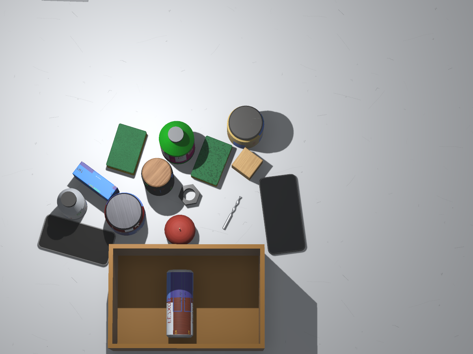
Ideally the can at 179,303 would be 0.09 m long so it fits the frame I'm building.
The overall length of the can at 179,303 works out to 0.13 m.
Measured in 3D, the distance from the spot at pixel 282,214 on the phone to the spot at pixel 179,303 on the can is 0.28 m.
